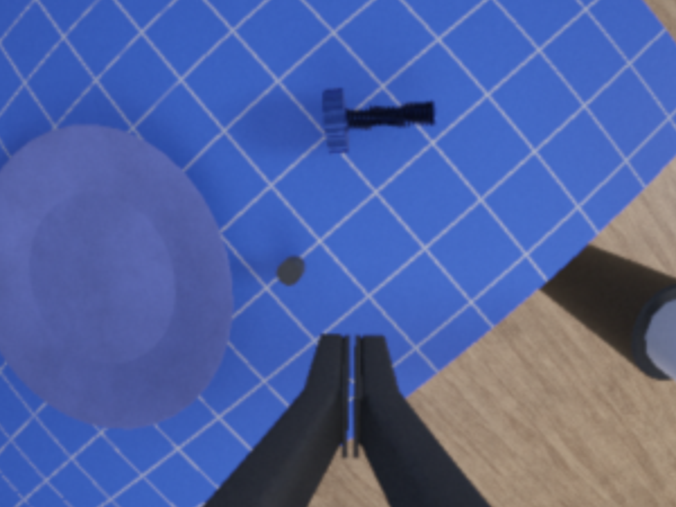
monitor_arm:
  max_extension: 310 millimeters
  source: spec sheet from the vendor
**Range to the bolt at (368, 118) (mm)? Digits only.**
367

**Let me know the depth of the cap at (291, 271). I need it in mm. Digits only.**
394

